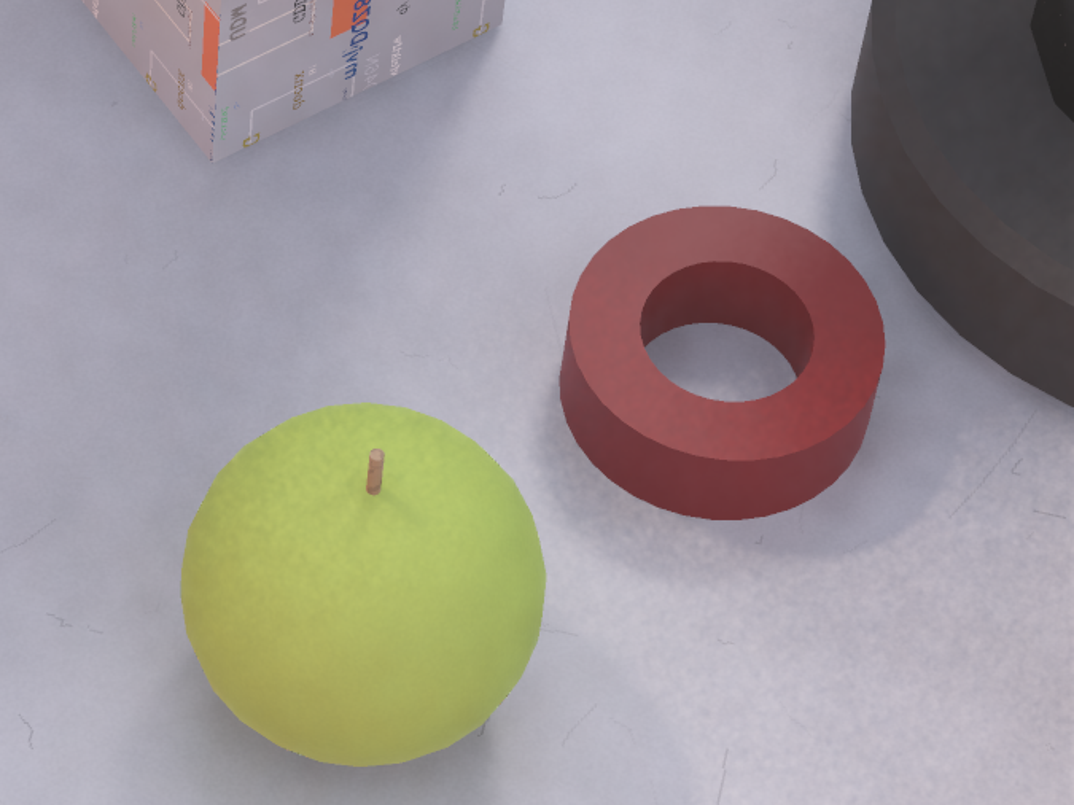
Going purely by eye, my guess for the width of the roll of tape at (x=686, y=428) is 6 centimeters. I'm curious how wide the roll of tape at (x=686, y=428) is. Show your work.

Distance from the camera ≈ 86.6 cm
Endpoints: (565, 338), (876, 388)
Size in pixels = sqrt((876 - 565)^2 + (388 - 338)^2) = 315 px
Focal length ≈ 4760 px
Physical size = distance from the camera * size in pixels / focal length = 86.6 * 315 / 4760 = 5.7 cm
